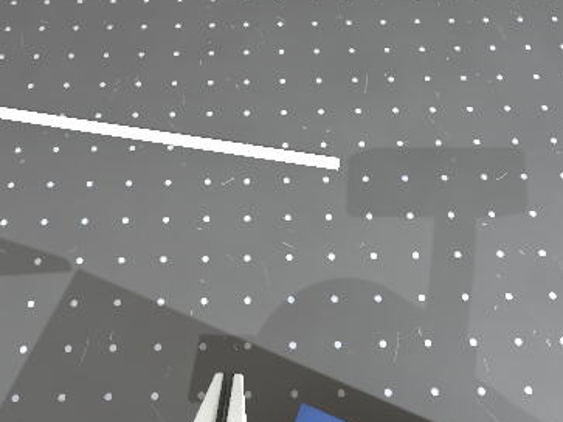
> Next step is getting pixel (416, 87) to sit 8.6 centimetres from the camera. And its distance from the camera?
24.8 centimetres.
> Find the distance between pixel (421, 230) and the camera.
21.7 centimetres.
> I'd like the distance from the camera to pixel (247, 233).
21.2 centimetres.
